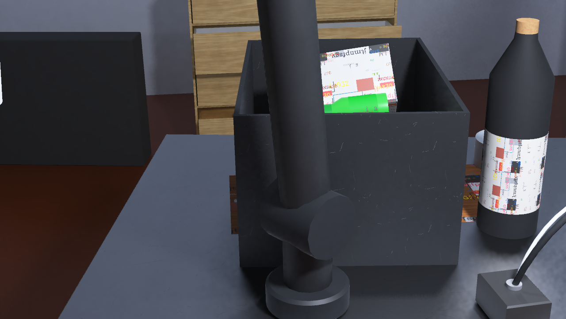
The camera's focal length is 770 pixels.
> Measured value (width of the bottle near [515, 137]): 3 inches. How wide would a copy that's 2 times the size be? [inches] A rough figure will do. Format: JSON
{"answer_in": 6}
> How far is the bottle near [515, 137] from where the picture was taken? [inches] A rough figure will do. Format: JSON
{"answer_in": 37}
